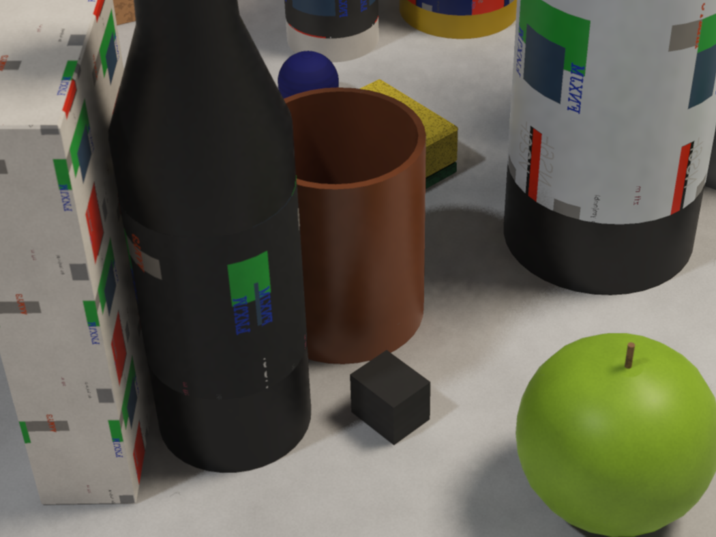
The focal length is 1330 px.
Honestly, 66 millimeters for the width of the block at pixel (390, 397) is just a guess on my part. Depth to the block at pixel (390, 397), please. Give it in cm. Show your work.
Physical size: about 3.4 cm
Edges: (356, 369), (424, 423)
Size in the image = sqrt((424 - 356)^2 + (423 - 369)^2) = 87 px
Distance = focal length * physical size / size in the image = 1330 * 3.4 / 87 = 52.0 cm
